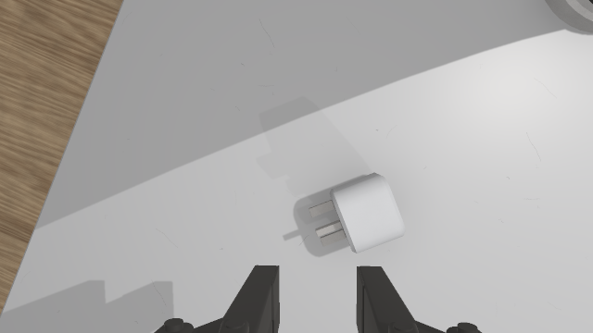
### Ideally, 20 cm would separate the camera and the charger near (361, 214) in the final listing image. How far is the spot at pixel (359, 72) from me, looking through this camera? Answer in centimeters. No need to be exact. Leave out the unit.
29

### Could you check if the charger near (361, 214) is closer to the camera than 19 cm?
No

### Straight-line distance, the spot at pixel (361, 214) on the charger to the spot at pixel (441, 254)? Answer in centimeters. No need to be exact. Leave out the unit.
8

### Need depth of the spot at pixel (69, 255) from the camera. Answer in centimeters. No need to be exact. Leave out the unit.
31

